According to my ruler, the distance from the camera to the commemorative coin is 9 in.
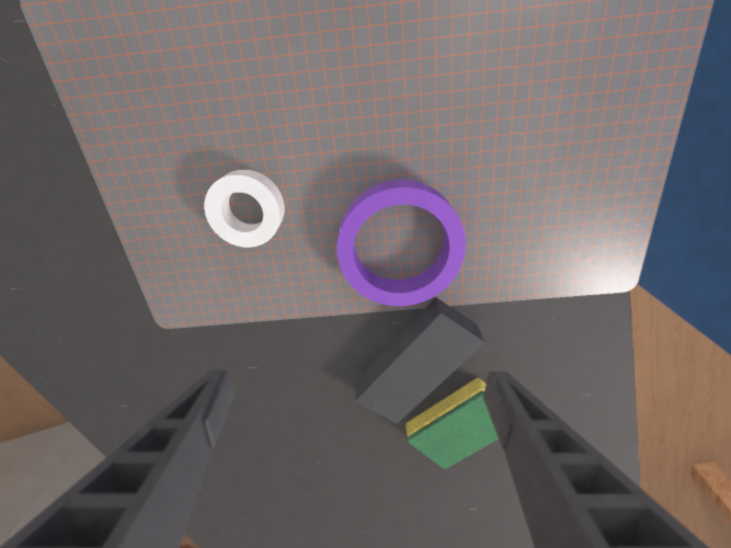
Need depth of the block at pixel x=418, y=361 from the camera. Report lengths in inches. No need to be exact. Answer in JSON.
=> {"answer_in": 14}
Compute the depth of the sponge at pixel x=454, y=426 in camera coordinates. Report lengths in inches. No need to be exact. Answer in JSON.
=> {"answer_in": 15}
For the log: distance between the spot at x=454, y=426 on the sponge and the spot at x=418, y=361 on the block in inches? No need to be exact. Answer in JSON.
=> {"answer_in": 4}
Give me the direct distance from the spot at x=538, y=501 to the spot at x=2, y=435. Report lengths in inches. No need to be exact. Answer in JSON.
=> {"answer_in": 83}
